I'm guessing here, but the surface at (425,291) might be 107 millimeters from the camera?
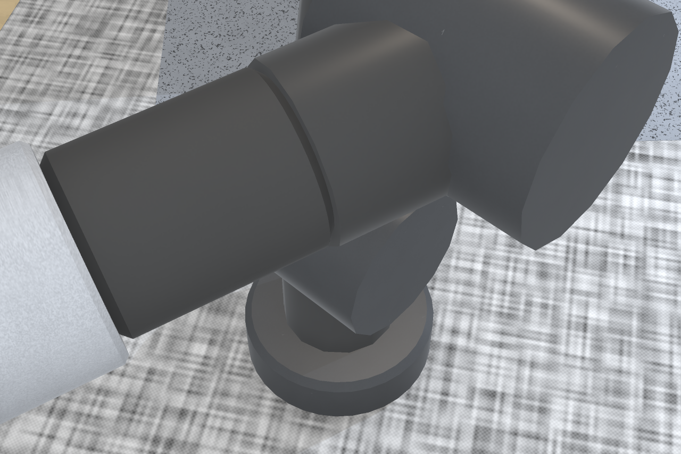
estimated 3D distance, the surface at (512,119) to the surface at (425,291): 319 millimeters.
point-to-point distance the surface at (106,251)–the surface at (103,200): 14 millimeters.
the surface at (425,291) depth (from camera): 597 millimeters.
